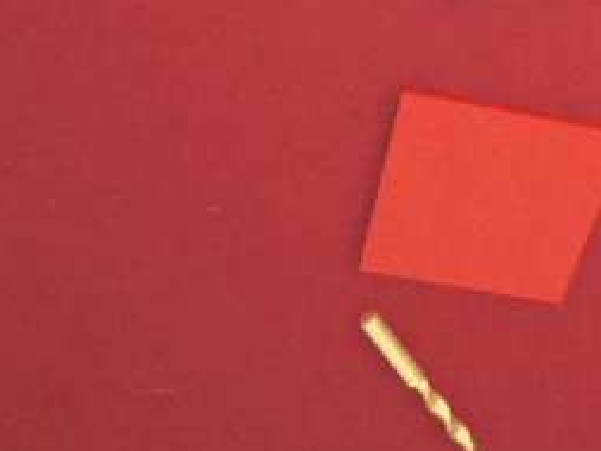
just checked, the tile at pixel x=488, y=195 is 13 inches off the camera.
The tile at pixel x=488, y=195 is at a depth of 13 inches.
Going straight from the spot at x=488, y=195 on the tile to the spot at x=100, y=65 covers 5 inches.
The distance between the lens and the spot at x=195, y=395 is 16 inches.
